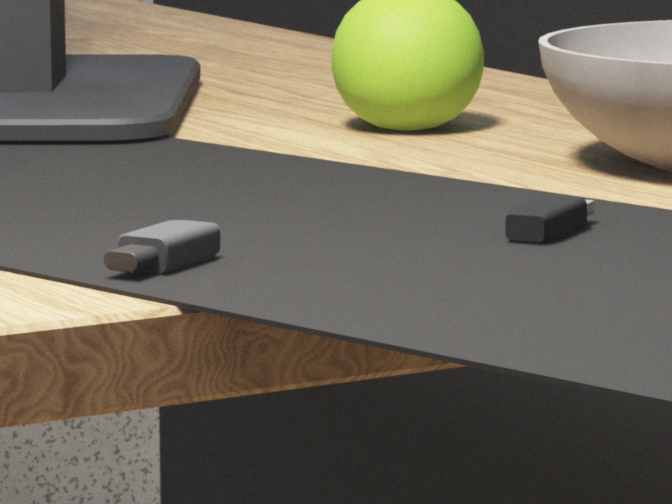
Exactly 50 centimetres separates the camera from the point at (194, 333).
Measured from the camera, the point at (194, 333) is 50 centimetres away.
